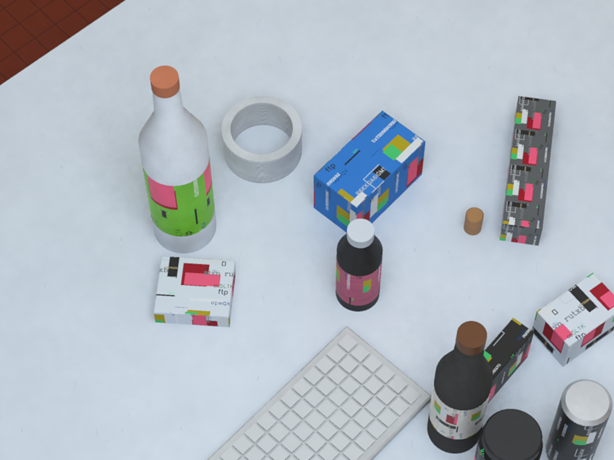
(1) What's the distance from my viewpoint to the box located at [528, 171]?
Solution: The distance from the camera to the box located at [528, 171] is 1.86 m.
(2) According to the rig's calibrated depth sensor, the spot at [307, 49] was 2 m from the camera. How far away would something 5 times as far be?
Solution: It works out to 10 m.
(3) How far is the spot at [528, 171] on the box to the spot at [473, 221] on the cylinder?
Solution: The spot at [528, 171] on the box and the spot at [473, 221] on the cylinder are 0.09 m apart.
